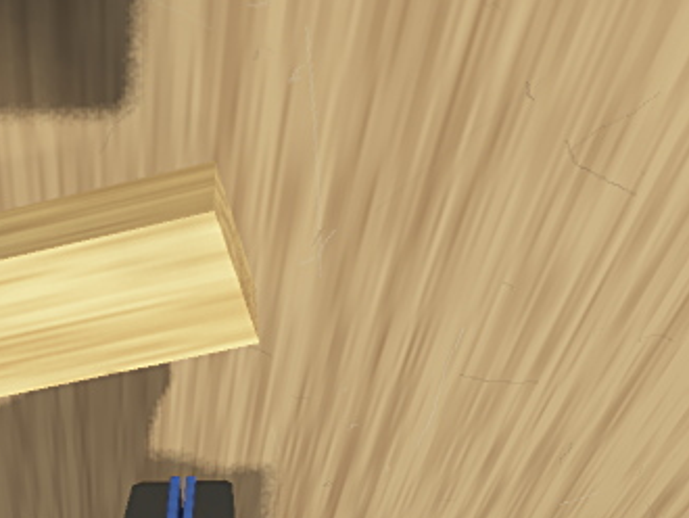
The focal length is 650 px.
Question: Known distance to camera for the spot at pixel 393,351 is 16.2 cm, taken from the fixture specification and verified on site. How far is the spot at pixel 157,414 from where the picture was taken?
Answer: Roughly 16.4 cm

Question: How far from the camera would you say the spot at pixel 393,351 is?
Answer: 16.2 cm

